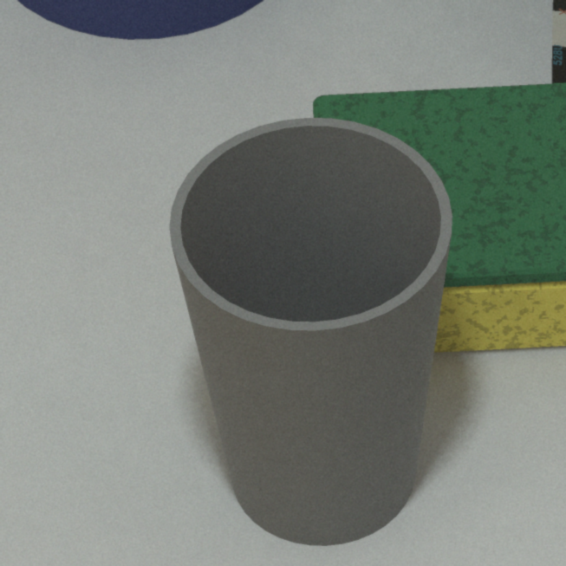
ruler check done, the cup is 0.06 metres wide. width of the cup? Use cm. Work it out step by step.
Real size = 6.0 cm (as stated)
So the width is 6.0 cm.
